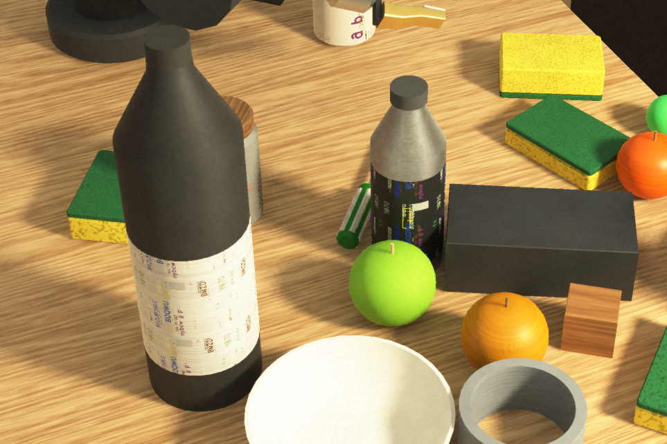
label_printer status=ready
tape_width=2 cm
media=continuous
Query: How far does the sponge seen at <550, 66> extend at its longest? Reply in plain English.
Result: It measures roughly 10.4 cm.
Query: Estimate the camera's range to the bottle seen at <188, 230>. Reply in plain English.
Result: Roughly 91.9 cm from the viewpoint.
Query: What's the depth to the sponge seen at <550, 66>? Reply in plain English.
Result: It's roughly 133.8 cm from the lens.
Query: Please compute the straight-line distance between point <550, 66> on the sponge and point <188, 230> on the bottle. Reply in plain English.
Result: Approximately 52.5 cm.
